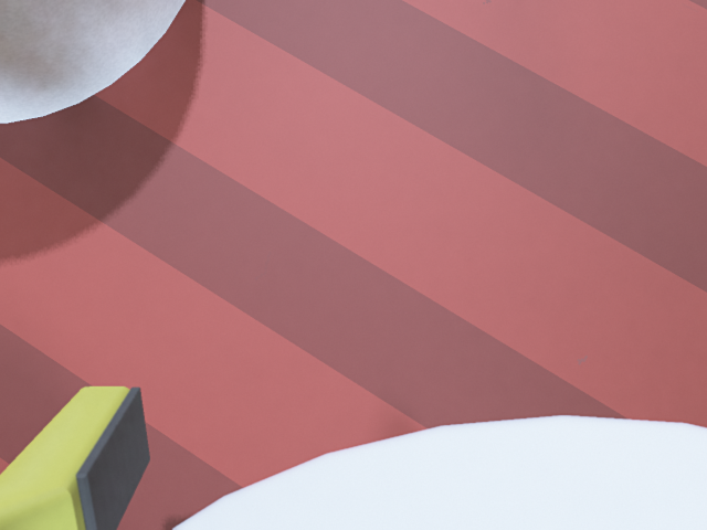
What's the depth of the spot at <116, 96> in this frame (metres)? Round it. Around 0.14m.
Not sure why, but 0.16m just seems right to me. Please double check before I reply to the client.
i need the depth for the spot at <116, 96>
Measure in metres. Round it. Around 0.14m.
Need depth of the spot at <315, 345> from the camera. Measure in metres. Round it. Around 0.13m.
